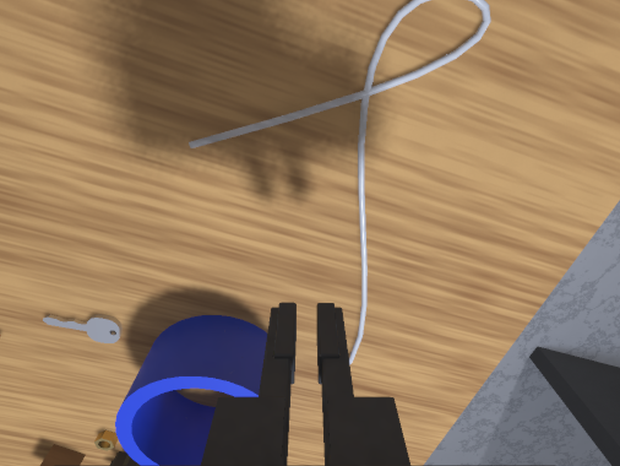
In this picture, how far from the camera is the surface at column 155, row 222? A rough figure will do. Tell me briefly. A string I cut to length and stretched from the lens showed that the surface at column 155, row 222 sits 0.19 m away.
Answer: That's 0.19 m.
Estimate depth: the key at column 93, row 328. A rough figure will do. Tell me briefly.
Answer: 0.22 m from the camera.
